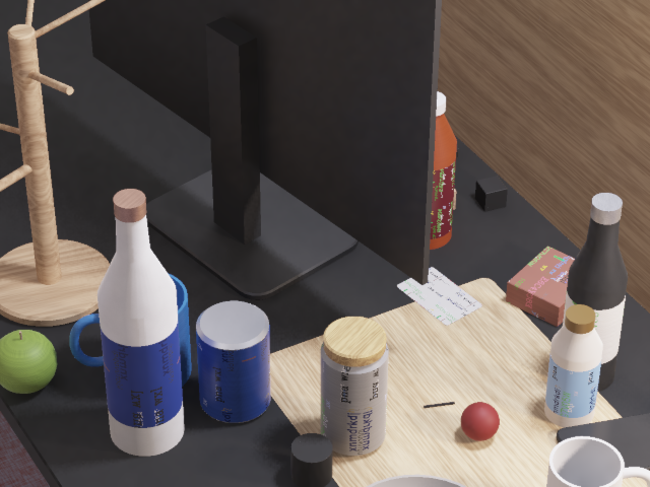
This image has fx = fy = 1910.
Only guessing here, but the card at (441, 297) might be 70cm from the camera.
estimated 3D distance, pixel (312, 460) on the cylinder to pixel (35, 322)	39cm
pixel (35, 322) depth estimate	208cm
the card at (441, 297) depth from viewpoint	213cm
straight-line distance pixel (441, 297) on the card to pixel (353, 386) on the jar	29cm
